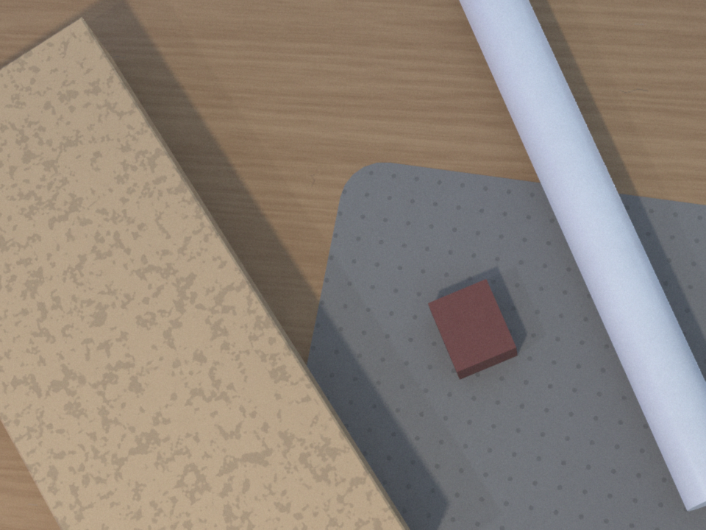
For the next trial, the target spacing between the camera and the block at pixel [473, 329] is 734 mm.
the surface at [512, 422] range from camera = 549 mm
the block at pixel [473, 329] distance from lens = 545 mm
